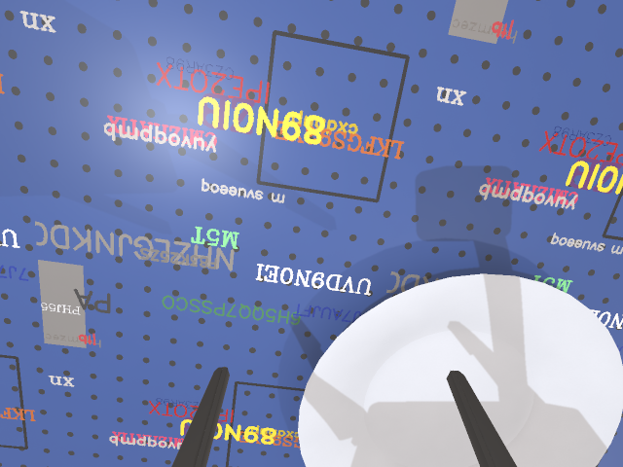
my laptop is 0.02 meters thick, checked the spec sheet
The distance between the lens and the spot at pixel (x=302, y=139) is 0.147 meters.
